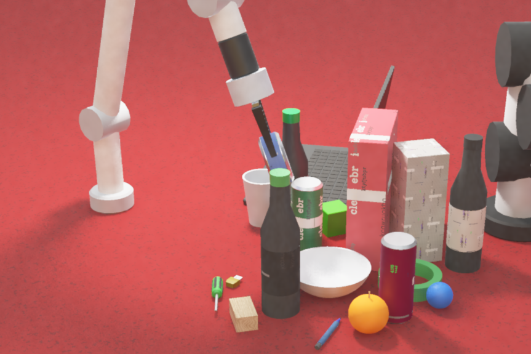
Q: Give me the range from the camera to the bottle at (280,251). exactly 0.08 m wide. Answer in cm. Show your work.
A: Actual size = 8.0 cm (from the question)
Edges: (260, 243), (299, 243)
Size in pixels = 299 − 260 = 39 px
Focal length ≈ 960 px
Depth = focal length × actual size / size in pixels = 960 × 8.0 / 39 = 196.9 cm
